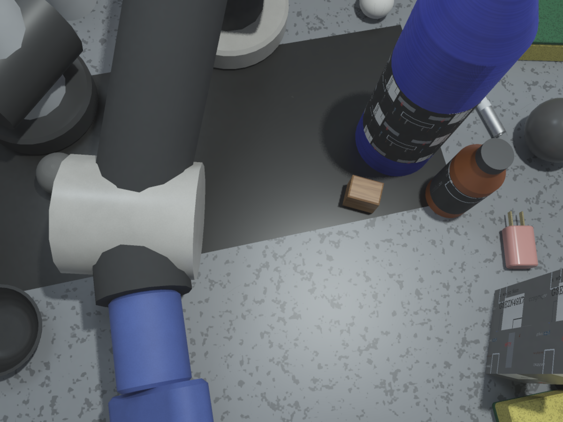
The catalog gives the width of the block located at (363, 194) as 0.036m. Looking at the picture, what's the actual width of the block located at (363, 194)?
0.036m

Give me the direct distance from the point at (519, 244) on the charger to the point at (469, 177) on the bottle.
About 0.117m

